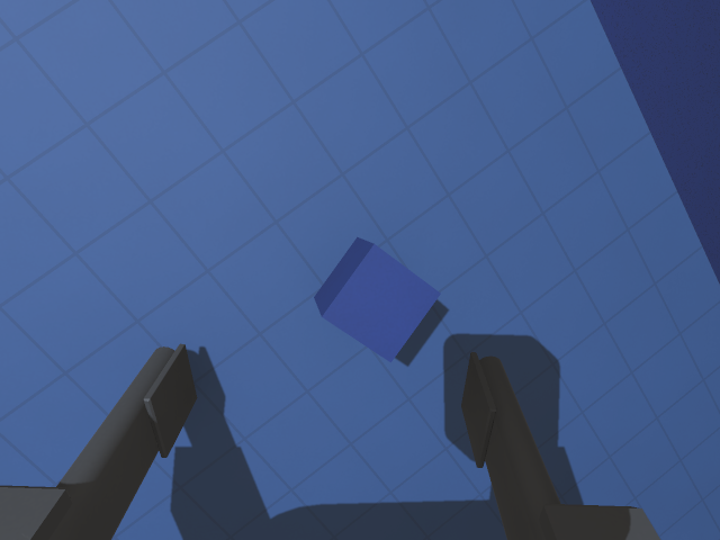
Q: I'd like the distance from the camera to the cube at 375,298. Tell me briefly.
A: 10.8 centimeters, roughly.
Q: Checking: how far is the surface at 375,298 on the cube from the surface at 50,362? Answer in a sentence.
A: The distance is about 9.3 centimeters.
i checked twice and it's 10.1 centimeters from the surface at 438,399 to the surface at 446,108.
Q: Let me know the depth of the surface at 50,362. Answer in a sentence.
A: It's 12.3 centimeters away.
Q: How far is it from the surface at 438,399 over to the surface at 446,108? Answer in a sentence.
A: I get 10.1 centimeters.
